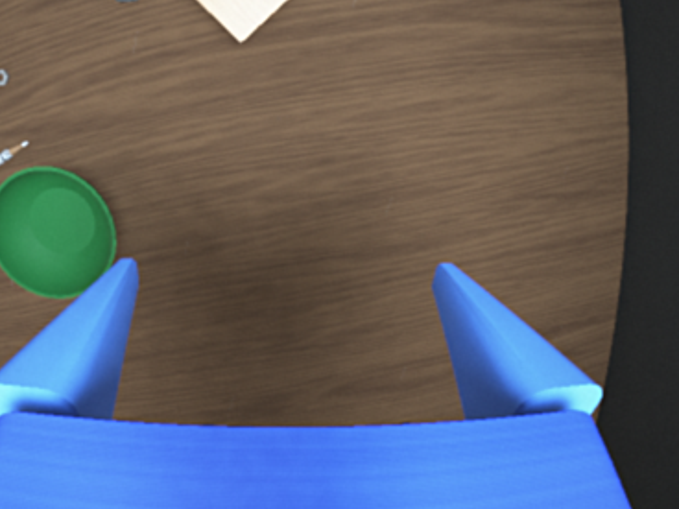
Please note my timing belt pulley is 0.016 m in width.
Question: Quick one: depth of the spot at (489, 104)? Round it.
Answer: Approx. 0.45 m

